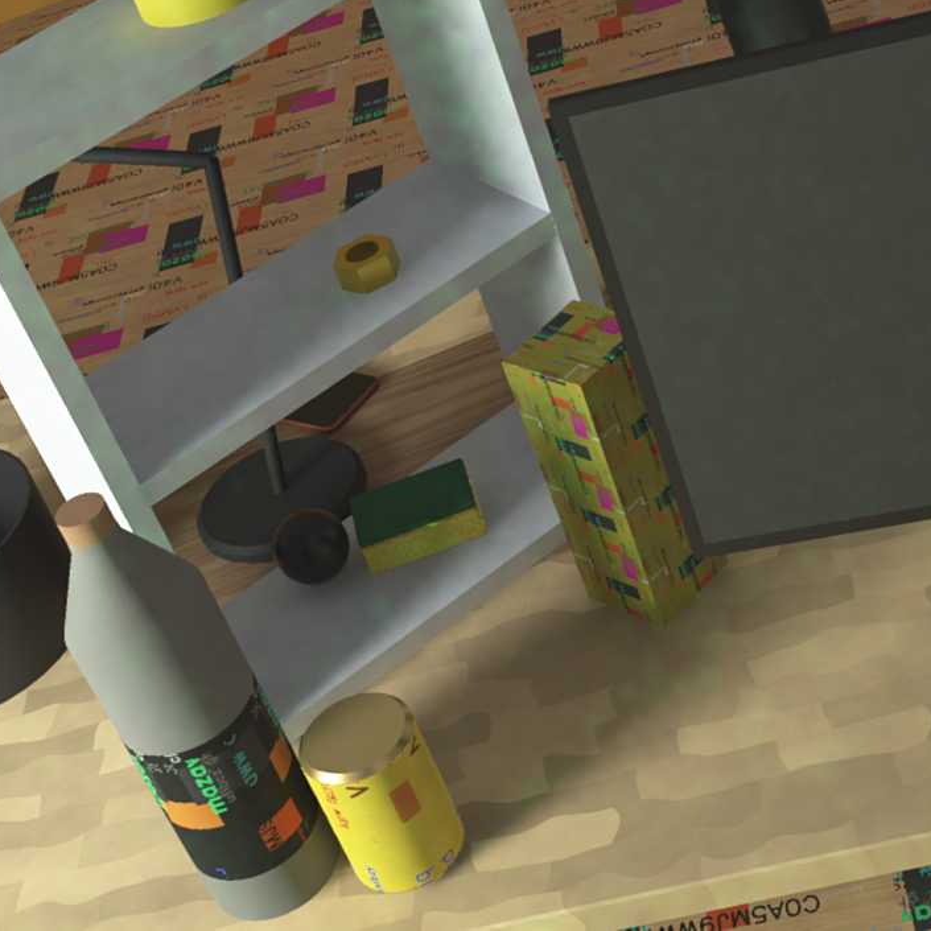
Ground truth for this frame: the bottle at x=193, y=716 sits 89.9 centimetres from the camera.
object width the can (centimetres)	5.4
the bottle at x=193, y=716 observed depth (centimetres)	89.9
